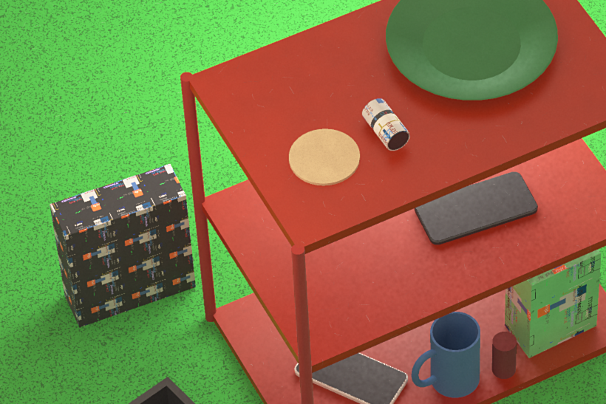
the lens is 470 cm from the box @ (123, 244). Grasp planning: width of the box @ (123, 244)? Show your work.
Distance from the camera = 470.0 cm, as given
Endpoints: (60, 267), (188, 224)
Apparent size = √((188 - 60)² + (267 - 224)²) = 135 px
Focal length ≈ 3030 px
True size = distance from the camera × apparent size / focal length = 470.0 × 135 / 3030 = 20.9 cm
